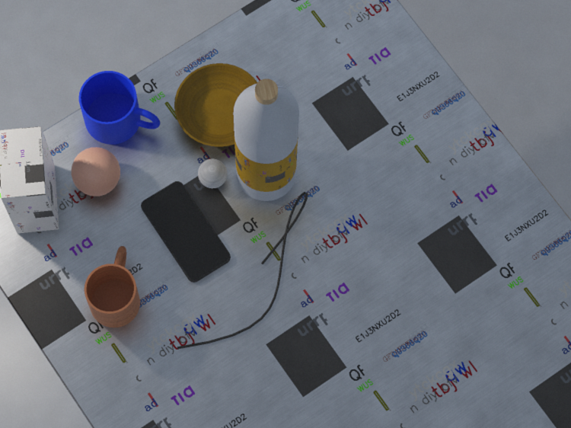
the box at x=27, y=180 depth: 2.23 metres
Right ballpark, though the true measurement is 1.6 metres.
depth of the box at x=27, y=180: 1.6 metres
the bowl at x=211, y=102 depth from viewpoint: 1.75 metres
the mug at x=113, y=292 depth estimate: 1.68 metres
